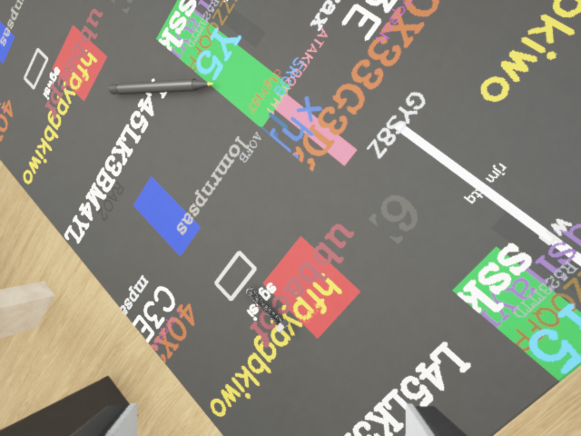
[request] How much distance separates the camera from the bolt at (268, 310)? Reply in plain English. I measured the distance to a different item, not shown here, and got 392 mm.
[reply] That's 254 mm.
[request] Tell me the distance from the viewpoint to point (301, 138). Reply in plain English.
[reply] It's about 248 mm away.
